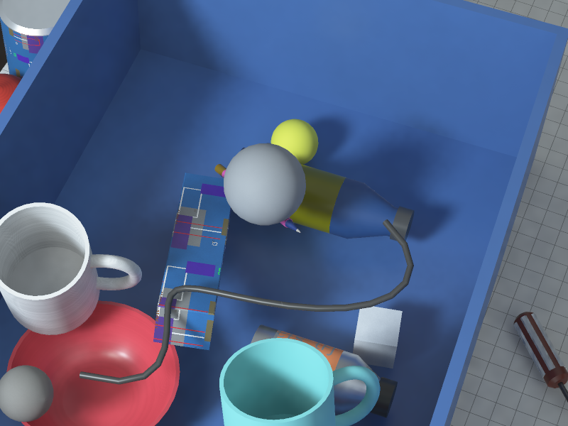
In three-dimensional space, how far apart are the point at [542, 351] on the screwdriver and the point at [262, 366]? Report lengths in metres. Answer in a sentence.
A string stretched from the point at [542, 351] on the screwdriver to the point at [262, 366] would measure 0.269 m.
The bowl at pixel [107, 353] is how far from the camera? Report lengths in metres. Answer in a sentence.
The scene depth at the bowl at pixel [107, 353] is 1.191 m.
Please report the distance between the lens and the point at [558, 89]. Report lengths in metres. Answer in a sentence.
Along the camera's viewing axis, the point at [558, 89] is 1.395 m out.
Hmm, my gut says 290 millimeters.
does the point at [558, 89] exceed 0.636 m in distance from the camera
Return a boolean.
true
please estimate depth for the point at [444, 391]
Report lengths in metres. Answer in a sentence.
Seen from the camera, the point at [444, 391] lies at a depth of 0.999 m.
